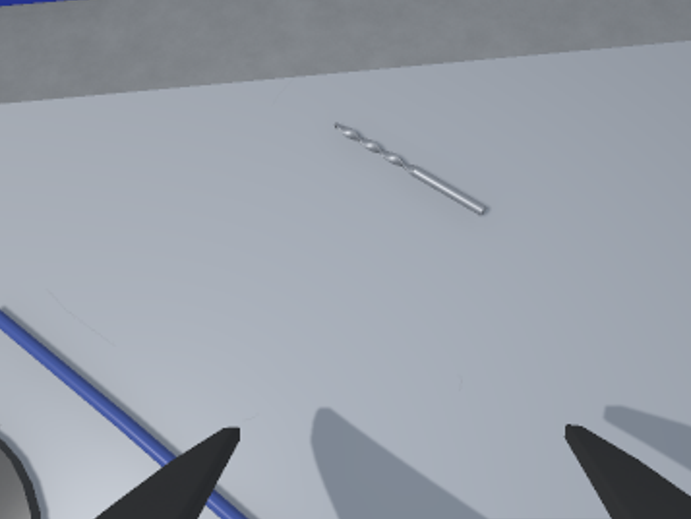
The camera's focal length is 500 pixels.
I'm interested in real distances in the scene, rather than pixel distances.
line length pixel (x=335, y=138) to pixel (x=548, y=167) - 0.077 metres
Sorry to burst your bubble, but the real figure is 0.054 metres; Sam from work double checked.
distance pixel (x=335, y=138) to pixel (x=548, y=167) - 0.054 metres
